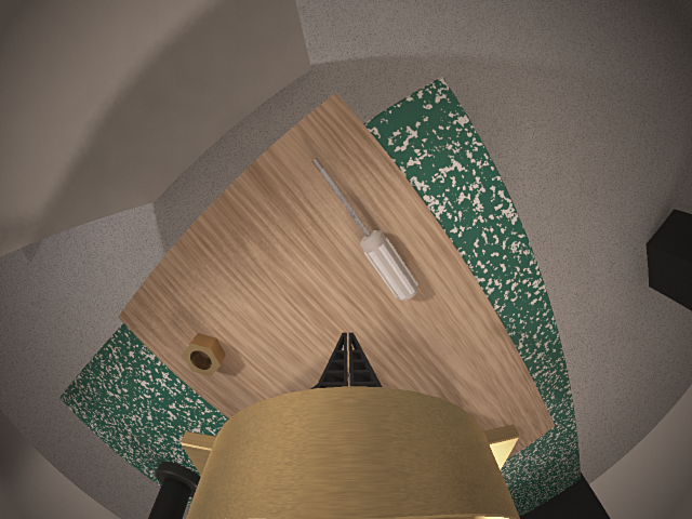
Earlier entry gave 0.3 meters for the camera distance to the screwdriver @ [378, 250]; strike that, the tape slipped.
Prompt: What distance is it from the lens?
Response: 0.24 meters

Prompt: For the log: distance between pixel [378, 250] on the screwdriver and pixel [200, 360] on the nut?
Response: 0.22 meters

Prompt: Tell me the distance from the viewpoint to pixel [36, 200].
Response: 0.34 meters

